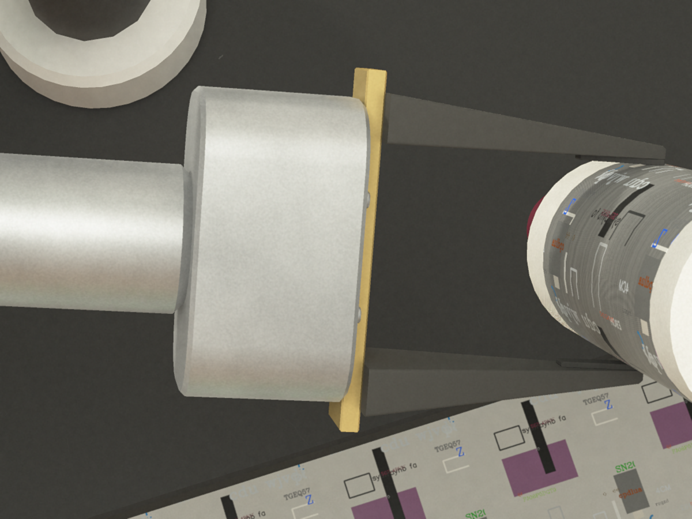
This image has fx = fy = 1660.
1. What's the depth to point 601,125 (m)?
0.8 metres
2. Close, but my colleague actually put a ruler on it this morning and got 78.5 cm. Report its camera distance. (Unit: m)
0.785 metres
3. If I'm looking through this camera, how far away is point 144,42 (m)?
0.758 metres
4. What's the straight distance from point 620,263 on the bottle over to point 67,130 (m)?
0.392 metres
